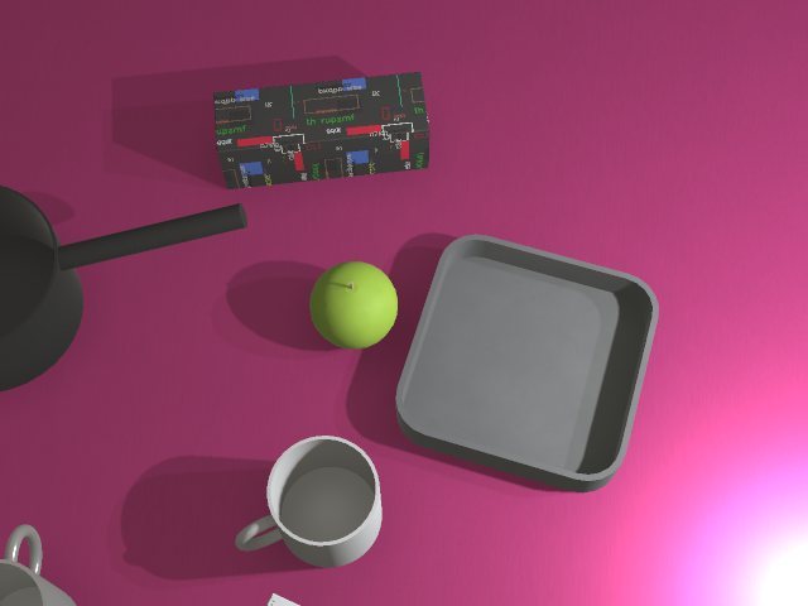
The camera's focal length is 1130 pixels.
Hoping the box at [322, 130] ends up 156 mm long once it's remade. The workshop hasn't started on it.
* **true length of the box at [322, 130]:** 200 mm
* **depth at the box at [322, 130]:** 1068 mm
